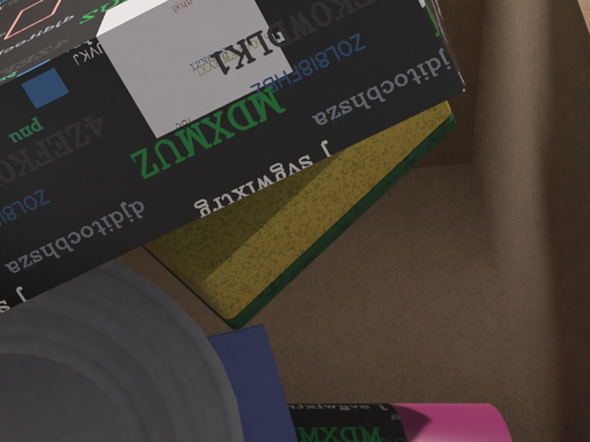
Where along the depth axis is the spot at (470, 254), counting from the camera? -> 709 millimetres.
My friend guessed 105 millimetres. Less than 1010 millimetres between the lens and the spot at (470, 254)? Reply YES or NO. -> YES.
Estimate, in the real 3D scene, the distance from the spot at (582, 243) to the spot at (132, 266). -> 264 millimetres.
